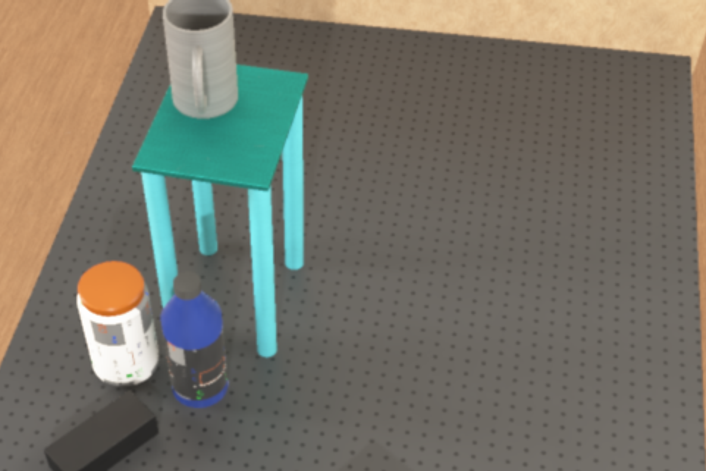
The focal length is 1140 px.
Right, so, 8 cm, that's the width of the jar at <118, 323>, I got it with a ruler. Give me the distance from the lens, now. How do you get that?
True span ≈ 8.0 cm (your figure)
Edges: (86, 331), (152, 315)
Span in pixels = √((152 − 86)² + (331 − 315)²) = 68 px
Distance = focal length × true span ÷ span in pixels = 1140 × 8.0 ÷ 68 = 134.1 cm
